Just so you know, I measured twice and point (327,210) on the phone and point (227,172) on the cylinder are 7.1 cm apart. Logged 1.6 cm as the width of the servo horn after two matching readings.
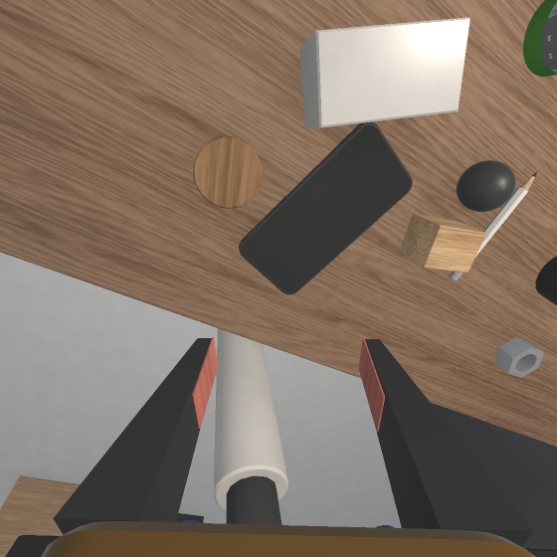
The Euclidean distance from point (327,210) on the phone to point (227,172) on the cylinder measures 7.1 cm.
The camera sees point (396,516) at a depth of 173.5 cm.
